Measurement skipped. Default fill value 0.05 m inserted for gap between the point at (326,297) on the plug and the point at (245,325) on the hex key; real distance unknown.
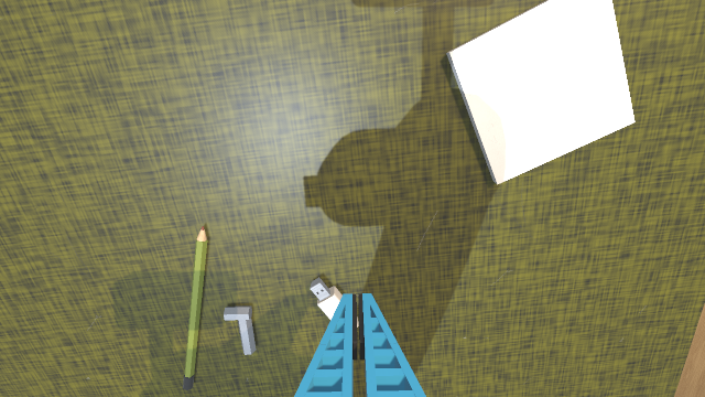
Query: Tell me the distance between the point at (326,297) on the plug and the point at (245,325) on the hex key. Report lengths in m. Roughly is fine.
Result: 0.06 m
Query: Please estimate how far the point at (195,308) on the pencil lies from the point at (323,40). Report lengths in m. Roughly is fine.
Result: 0.19 m
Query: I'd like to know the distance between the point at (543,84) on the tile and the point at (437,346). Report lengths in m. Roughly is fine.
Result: 0.19 m
